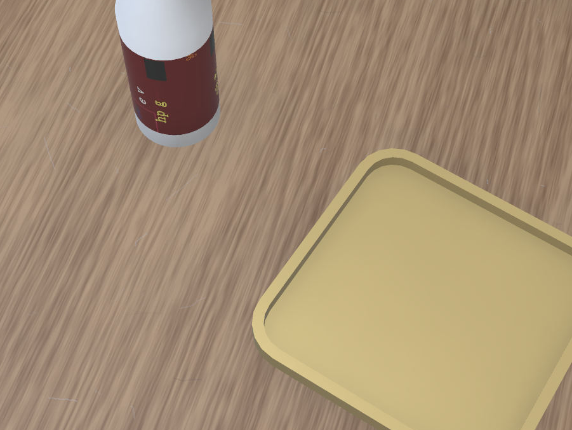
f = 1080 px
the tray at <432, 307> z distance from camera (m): 0.688
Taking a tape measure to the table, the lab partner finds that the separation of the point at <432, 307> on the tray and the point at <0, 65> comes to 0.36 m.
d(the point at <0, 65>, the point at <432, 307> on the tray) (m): 0.36
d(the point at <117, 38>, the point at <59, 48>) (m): 0.042
